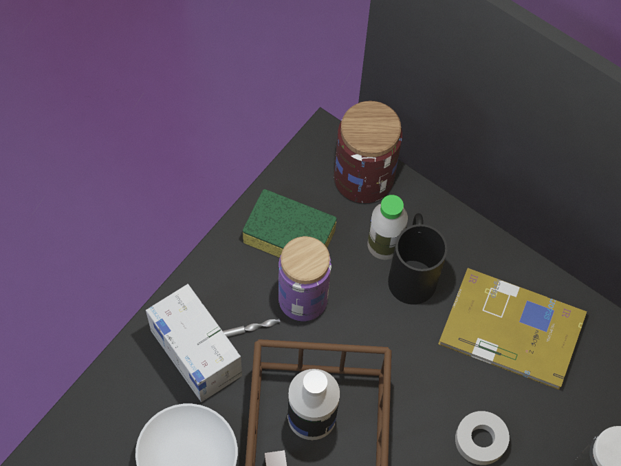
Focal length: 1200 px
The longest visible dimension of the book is 0.18 metres.
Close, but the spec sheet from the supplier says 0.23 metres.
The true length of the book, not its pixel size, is 0.23 metres.
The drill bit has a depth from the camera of 2.2 metres.
